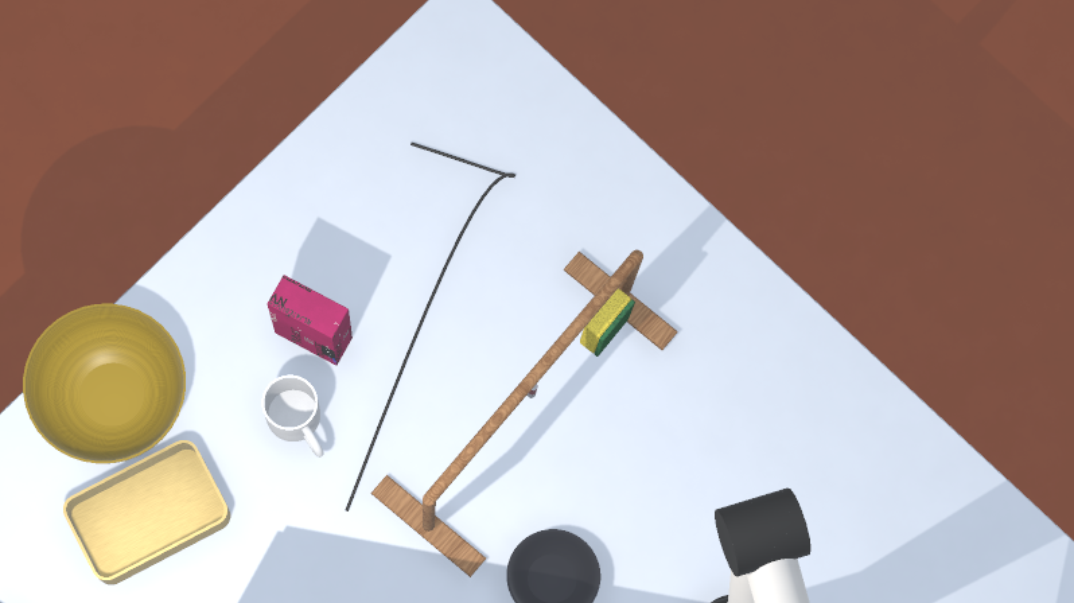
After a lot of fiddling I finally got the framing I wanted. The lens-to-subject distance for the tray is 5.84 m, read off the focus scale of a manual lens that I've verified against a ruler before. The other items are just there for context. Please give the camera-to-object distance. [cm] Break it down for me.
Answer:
Depth = 584.0 cm (from the question)
Answer: 584.0 cm
